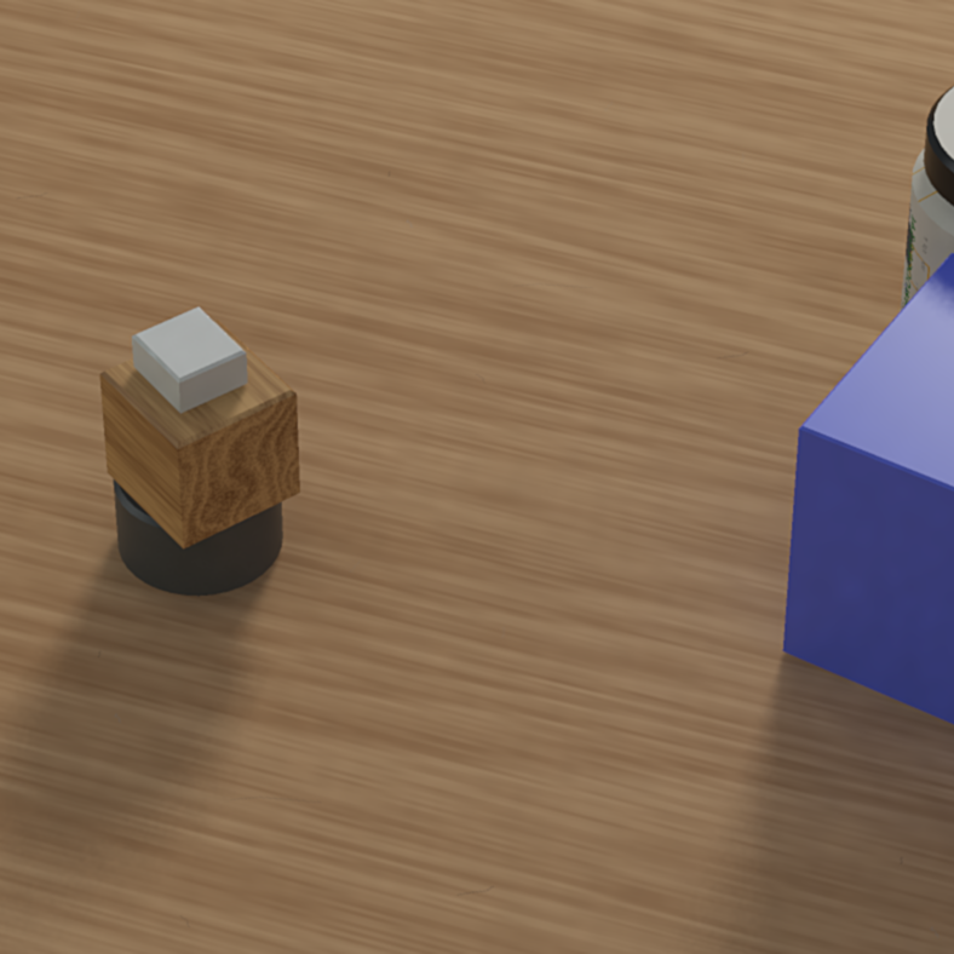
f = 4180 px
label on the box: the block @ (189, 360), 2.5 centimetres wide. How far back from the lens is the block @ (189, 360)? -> 111.6 centimetres
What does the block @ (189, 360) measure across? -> 2.5 centimetres
